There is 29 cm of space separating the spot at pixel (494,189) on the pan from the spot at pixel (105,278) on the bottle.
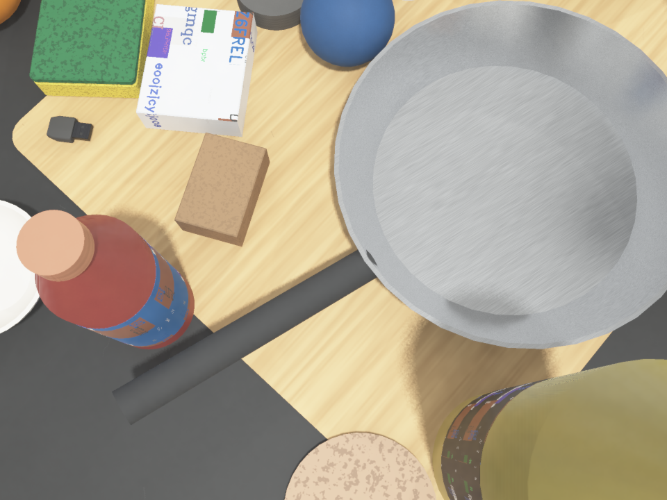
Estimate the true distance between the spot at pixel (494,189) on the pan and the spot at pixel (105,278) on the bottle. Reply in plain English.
It comes to 29 cm.
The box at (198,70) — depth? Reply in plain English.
50.9 cm.
